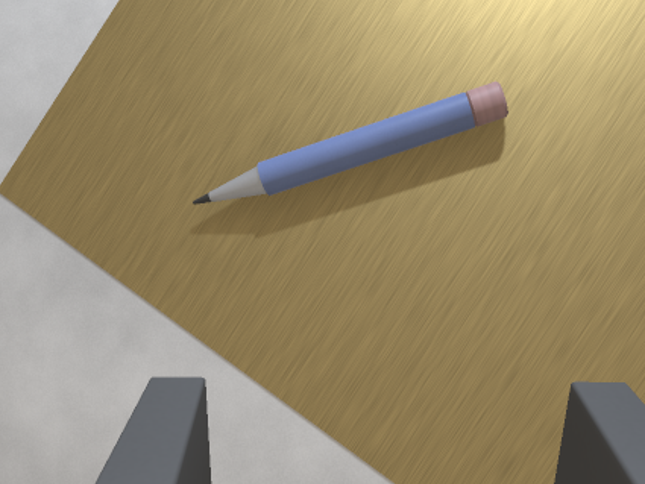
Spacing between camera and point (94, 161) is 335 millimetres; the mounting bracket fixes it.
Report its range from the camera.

335 millimetres

